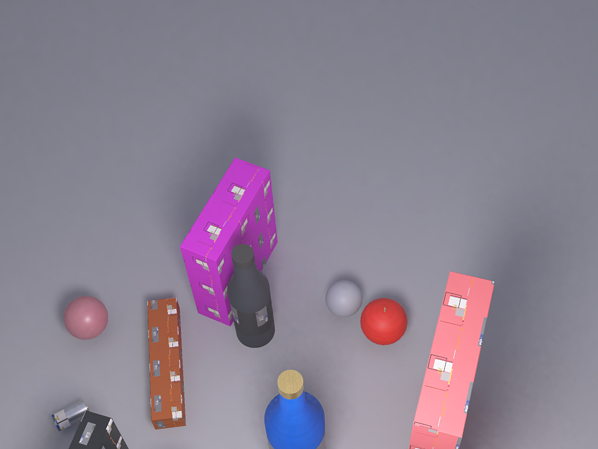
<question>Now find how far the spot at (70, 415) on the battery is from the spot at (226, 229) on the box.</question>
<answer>36 cm.</answer>
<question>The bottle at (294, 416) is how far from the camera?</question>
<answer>116 cm.</answer>
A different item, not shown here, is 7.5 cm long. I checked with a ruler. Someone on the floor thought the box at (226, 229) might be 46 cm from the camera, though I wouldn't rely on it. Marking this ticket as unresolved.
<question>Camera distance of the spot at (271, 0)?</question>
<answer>186 cm.</answer>
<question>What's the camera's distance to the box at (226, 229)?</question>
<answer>135 cm.</answer>
